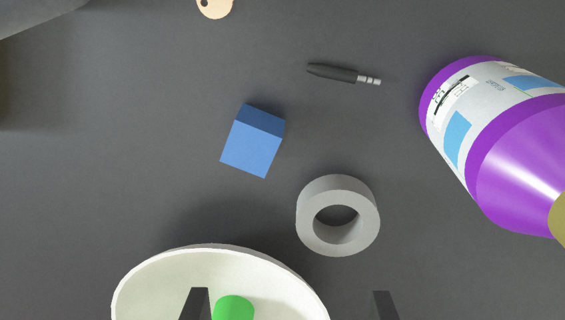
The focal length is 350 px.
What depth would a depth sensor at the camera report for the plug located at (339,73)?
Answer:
Somewhere near 19.2 cm.
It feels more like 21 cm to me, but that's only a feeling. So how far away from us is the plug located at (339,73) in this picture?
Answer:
19.2 cm.
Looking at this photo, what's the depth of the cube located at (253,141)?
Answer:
Roughly 19.2 cm.
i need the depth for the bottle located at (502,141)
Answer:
The bottle located at (502,141) sits about 12.6 cm away.
